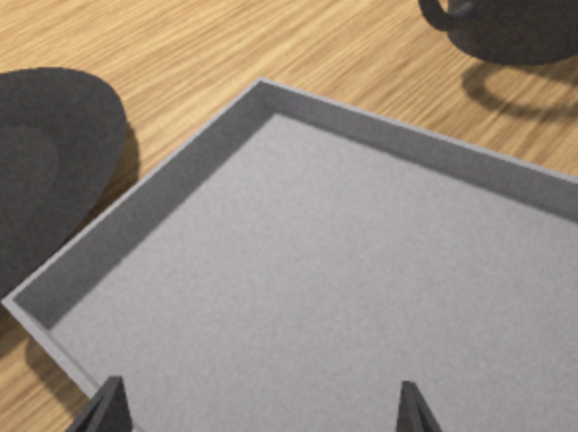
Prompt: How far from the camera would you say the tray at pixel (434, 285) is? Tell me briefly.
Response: 17.3 centimetres, roughly.

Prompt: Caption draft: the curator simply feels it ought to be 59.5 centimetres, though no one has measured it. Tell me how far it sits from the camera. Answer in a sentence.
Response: The tray at pixel (434, 285) sits about 17.3 centimetres away.

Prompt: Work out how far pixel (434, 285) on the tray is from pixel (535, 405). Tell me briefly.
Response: Estimated: 4.8 centimetres.

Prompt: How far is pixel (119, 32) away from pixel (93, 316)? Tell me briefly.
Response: approx 25.6 centimetres

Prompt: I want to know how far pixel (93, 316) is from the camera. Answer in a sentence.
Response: I'd say 19.4 centimetres.

